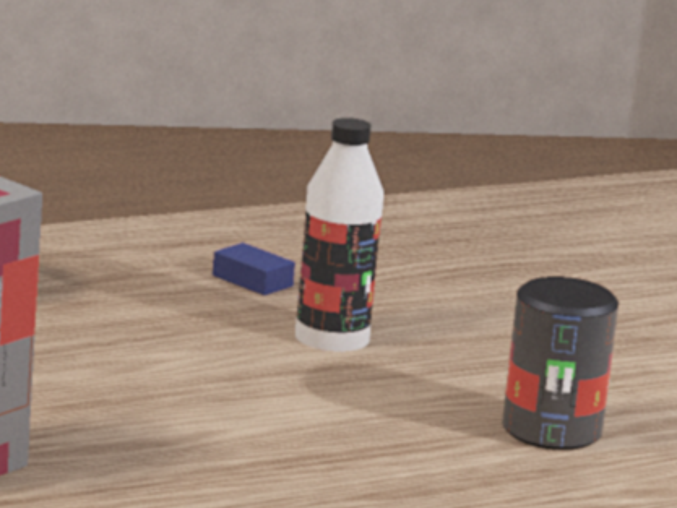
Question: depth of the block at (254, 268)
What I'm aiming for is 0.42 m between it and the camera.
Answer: 2.34 m

